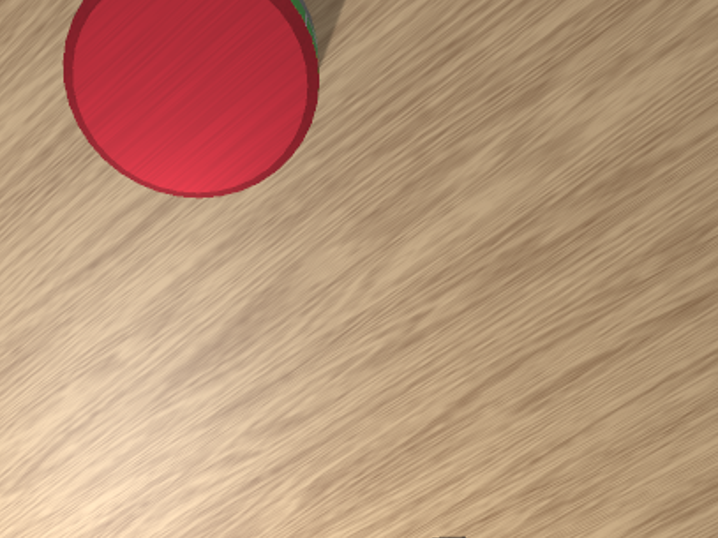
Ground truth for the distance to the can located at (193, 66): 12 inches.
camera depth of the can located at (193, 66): 12 inches
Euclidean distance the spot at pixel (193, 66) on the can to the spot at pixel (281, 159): 1.7 inches
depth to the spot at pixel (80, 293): 15.2 inches
